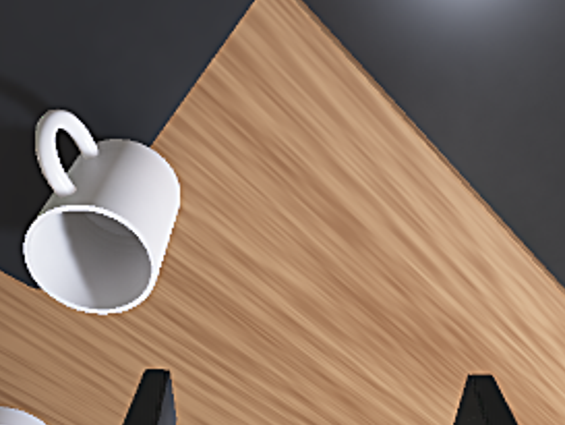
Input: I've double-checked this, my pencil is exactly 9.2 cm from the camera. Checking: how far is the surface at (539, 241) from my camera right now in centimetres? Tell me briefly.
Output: Somewhere near 135.2 cm.
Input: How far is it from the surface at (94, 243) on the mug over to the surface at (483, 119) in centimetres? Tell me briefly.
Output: roughly 99.7 cm
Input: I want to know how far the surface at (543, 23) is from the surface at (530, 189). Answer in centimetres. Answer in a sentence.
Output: It comes to 33.9 cm.
